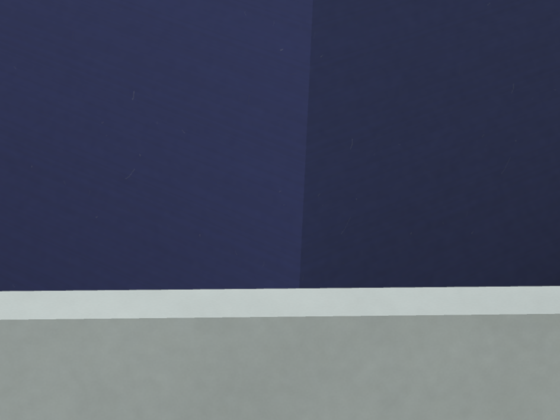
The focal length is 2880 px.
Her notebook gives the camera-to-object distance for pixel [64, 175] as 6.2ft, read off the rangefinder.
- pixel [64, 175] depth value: 6.2ft
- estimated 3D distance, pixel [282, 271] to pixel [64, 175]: 0.6ft
